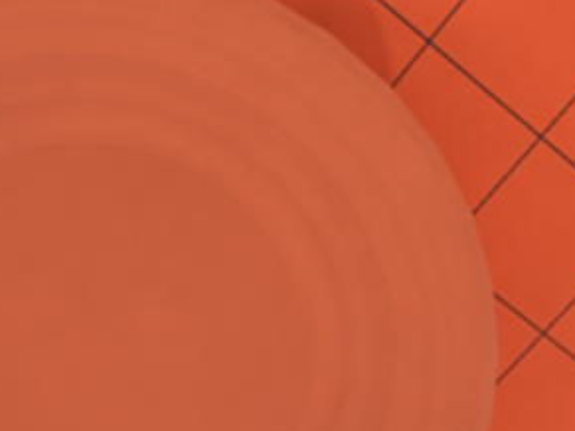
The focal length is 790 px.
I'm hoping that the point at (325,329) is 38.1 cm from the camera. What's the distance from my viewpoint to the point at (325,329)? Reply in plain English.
The camera is 18.8 cm from the point at (325,329).
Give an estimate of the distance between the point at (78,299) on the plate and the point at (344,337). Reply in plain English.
Roughly 6.4 cm in a straight line.
